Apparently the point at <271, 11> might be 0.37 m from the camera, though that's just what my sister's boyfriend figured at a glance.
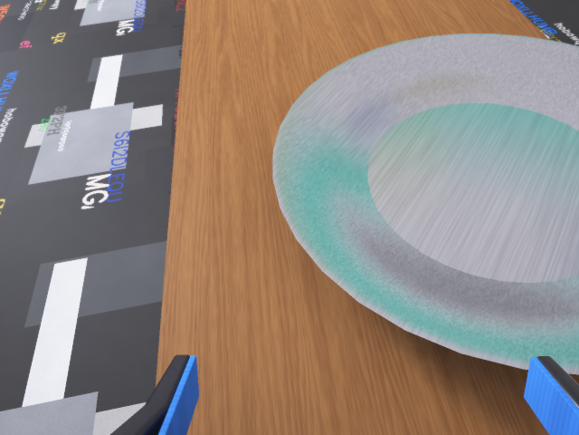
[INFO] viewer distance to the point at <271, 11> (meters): 0.41
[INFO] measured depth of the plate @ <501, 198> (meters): 0.233
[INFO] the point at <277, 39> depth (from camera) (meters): 0.375
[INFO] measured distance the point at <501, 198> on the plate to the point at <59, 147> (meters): 0.274
